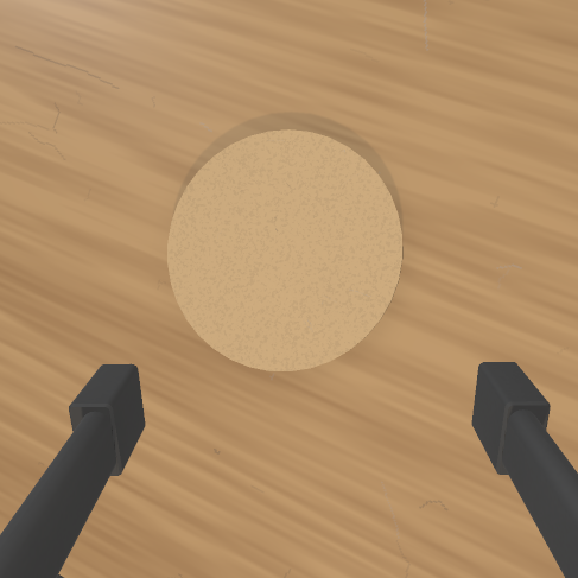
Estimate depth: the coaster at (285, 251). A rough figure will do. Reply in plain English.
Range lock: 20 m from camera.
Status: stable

Roughly 20 centimeters. The 20 m figure must have the wrong number or unit.

